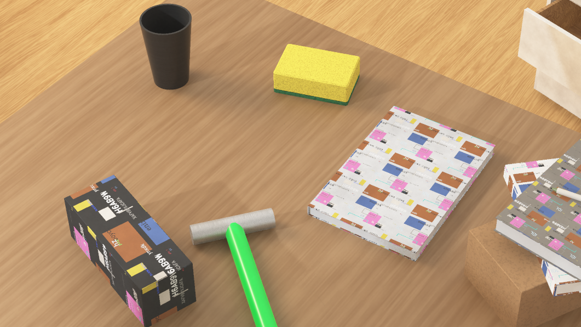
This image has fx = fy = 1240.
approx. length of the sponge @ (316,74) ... 0.12 meters
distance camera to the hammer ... 1.55 meters
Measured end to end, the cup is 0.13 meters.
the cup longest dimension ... 0.13 meters
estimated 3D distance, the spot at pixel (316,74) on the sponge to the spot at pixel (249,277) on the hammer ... 0.4 meters
